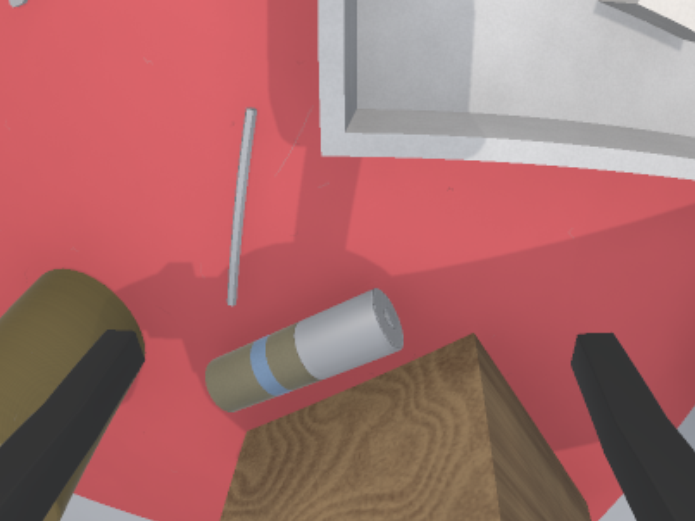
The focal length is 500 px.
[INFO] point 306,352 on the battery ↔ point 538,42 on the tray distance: 113 mm
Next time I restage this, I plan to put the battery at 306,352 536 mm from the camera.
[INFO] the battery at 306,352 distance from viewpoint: 153 mm
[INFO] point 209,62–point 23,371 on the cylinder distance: 107 mm
